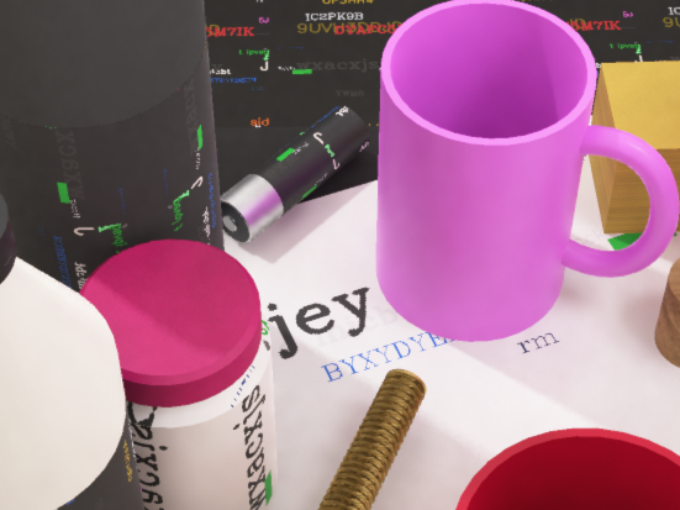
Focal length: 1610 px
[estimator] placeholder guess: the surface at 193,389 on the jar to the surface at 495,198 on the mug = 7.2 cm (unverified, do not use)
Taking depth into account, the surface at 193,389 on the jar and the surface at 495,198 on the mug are 13.2 cm apart.
